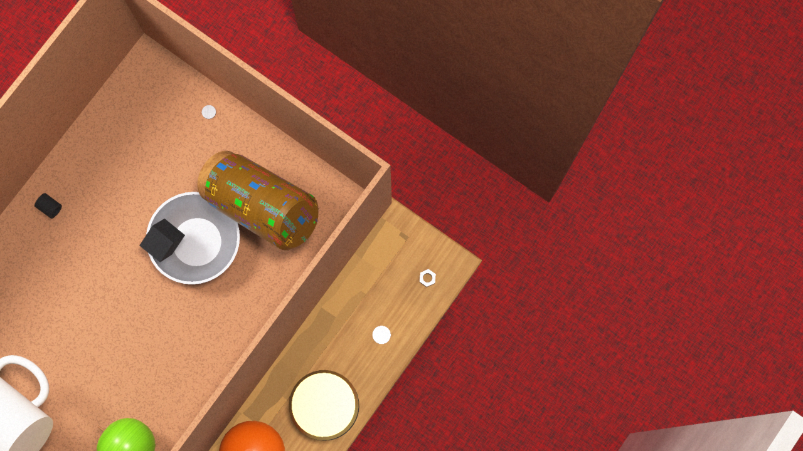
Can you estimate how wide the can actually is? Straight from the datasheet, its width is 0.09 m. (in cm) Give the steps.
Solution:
Actual size ≈ 9.0 cm (as stated)
Answer: 9.0 cm
